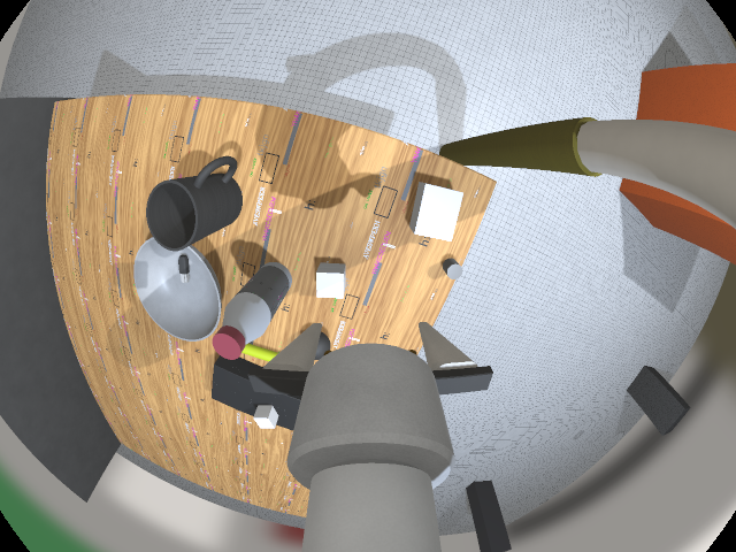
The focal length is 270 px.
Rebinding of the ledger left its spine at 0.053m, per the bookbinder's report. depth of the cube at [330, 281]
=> 0.328m
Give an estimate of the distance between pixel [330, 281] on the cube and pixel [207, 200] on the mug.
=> 0.171m
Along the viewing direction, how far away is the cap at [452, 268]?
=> 0.332m
